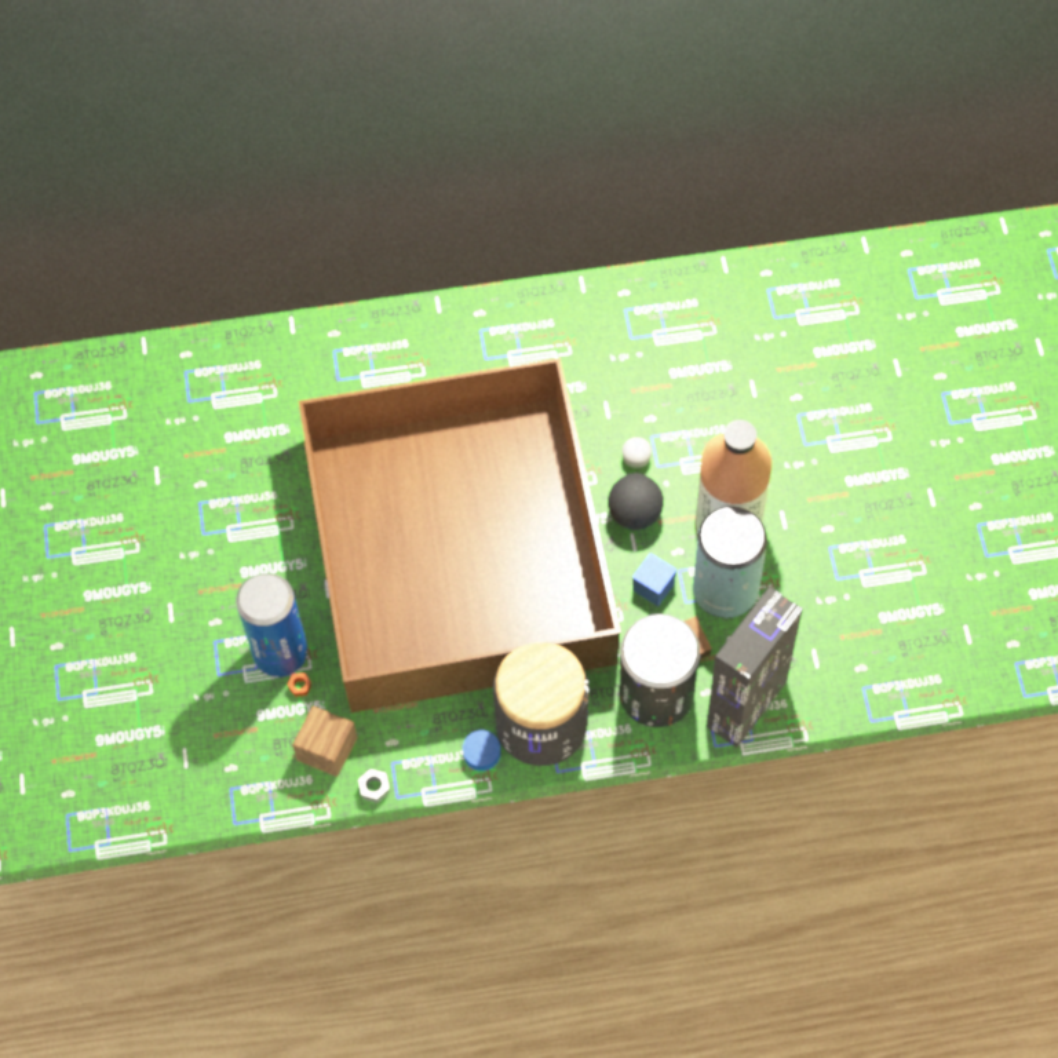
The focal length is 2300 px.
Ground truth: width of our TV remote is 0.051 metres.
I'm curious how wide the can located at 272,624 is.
~0.05 metres
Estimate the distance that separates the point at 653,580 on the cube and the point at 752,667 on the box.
~0.23 metres
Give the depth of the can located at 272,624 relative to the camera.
~2.12 metres
